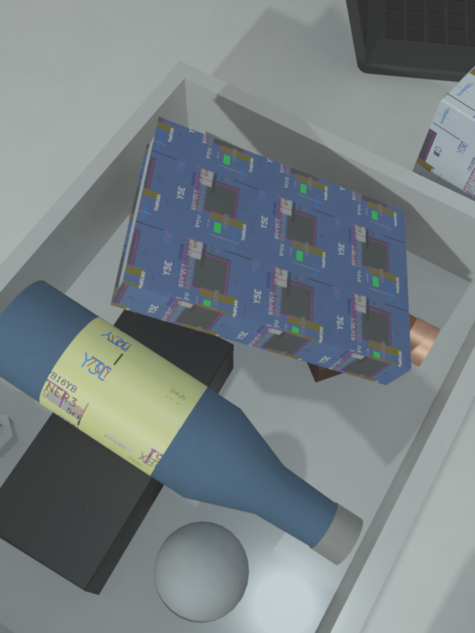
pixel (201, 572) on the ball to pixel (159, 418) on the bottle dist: 92 millimeters
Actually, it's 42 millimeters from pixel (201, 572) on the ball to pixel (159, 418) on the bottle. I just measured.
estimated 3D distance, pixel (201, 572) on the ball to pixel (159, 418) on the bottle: 42 millimeters
